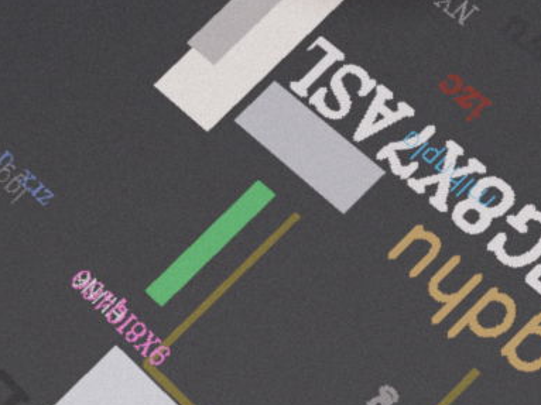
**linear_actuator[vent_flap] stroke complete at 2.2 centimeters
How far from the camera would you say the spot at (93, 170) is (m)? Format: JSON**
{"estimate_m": 0.342}

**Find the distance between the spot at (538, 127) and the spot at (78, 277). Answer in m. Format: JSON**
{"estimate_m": 0.073}

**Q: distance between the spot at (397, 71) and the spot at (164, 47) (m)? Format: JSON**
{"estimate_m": 0.04}

